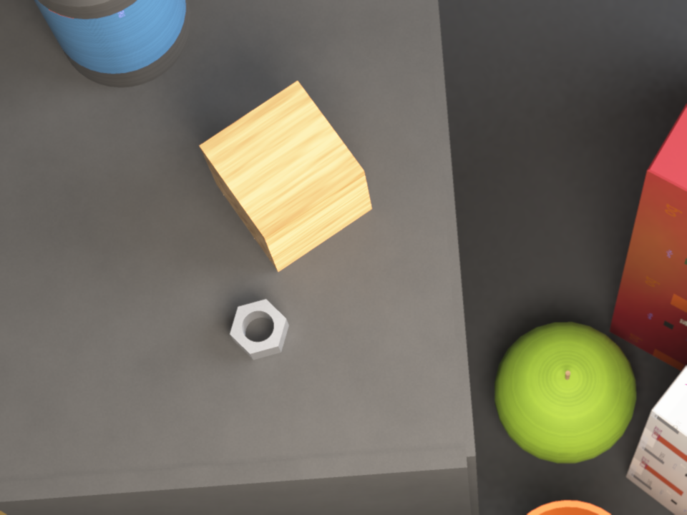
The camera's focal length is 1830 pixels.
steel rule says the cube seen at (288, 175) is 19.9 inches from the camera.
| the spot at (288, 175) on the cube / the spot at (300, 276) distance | 1.5 inches. |
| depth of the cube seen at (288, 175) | 19.9 inches. |
